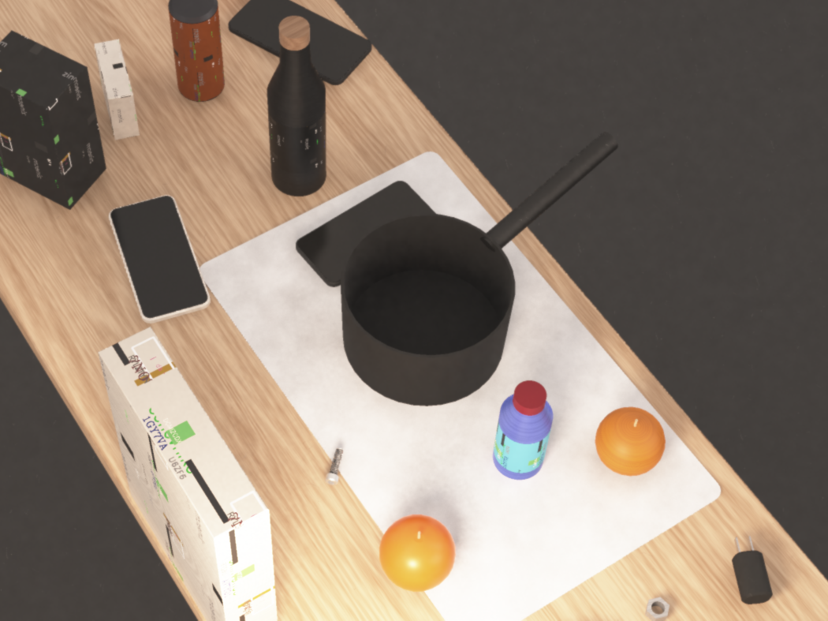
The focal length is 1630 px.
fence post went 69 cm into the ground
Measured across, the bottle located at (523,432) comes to 5 cm.
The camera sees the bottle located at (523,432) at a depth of 150 cm.
